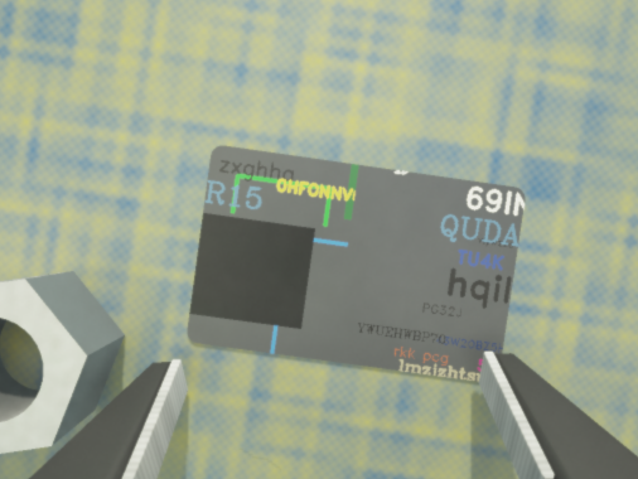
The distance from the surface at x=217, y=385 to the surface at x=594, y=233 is 4in.
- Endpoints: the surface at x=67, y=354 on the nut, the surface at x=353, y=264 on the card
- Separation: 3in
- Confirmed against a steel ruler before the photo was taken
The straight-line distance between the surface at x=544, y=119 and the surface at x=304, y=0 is 3in.
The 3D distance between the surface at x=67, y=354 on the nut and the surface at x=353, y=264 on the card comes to 3in.
